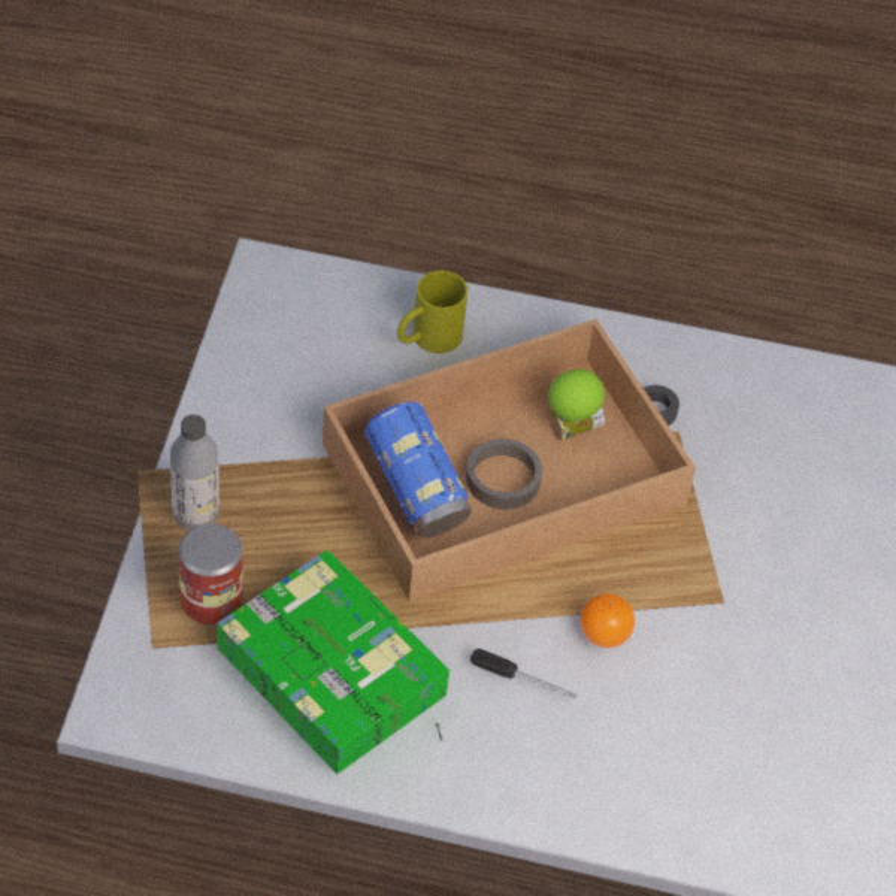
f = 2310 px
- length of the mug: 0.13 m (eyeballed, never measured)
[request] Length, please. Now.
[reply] Estimated 0.11 m.
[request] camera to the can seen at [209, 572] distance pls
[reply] Somewhere near 2.66 m.
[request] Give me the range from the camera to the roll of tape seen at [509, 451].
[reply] Roughly 2.9 m.
